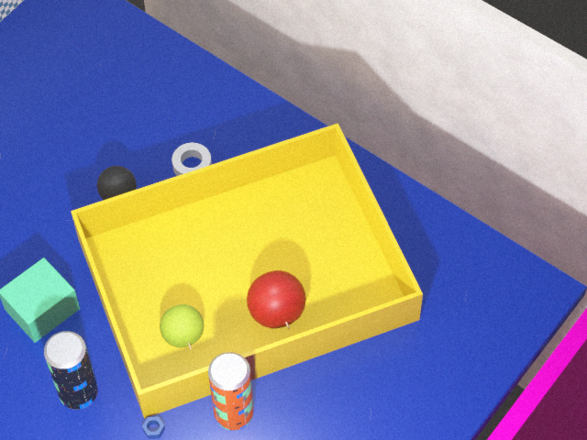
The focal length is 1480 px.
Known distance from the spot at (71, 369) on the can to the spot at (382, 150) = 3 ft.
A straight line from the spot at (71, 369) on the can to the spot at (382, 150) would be 3 ft long.
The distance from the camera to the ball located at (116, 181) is 7 ft.
